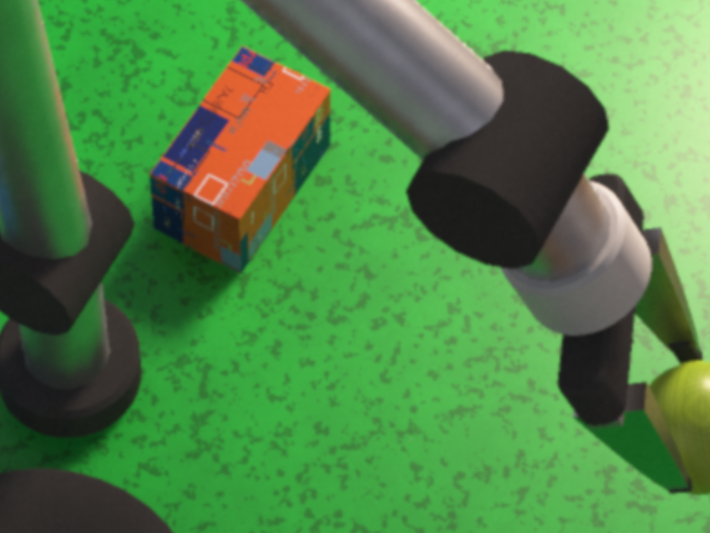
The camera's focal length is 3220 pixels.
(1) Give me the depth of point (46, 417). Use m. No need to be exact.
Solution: 2.1 m
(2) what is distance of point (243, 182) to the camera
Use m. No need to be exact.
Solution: 2.1 m
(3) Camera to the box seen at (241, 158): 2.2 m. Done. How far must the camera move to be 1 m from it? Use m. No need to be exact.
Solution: 1.2 m
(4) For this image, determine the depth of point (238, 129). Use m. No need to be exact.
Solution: 2.2 m
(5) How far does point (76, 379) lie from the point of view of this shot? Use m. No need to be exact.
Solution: 2.1 m
